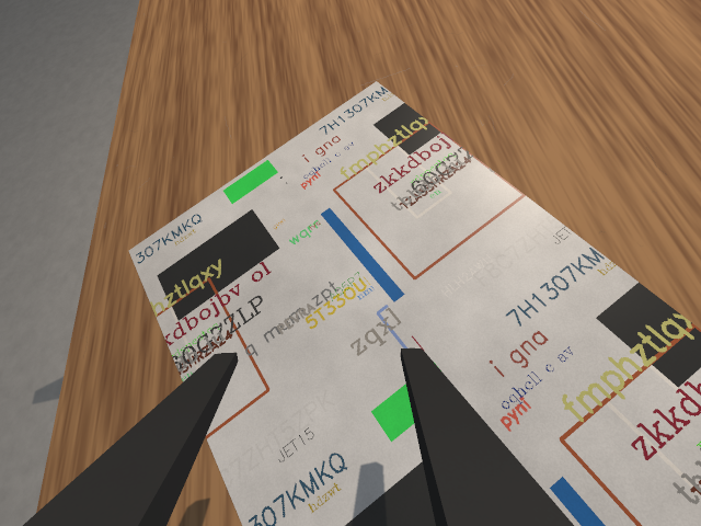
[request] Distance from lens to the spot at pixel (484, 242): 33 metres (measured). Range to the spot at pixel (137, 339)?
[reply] 0.205 metres
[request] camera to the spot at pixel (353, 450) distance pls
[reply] 0.158 metres
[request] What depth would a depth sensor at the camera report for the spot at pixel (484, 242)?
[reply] I think there's been a mix-up: it looks like 0.186 metres, not 33 metres.
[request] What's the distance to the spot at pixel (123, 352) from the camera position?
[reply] 0.203 metres
